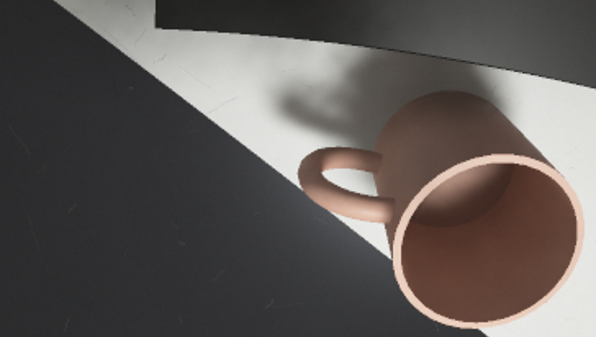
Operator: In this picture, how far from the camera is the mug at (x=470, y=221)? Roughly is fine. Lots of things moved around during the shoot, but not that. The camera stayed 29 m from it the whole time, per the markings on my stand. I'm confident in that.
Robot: About 29 cm, going by the photo. Is 29 m a typo?
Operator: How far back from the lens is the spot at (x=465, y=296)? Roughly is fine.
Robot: 23 cm
